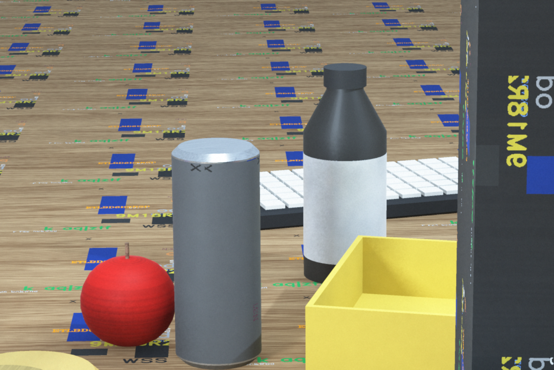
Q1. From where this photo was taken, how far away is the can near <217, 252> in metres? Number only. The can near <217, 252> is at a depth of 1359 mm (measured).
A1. 1.359

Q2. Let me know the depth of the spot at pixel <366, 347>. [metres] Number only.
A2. 1.358

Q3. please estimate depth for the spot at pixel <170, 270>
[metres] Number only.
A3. 1.644

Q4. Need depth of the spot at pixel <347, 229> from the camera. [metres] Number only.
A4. 1.583

